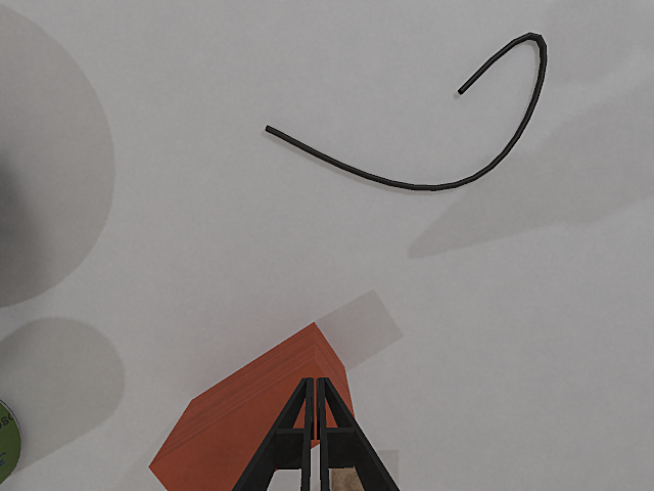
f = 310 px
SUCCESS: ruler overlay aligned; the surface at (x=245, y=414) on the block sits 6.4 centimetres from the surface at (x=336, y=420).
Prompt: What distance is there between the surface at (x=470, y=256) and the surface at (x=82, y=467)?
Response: about 26.6 centimetres

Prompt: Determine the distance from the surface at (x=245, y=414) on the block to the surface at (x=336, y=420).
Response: 6.4 centimetres

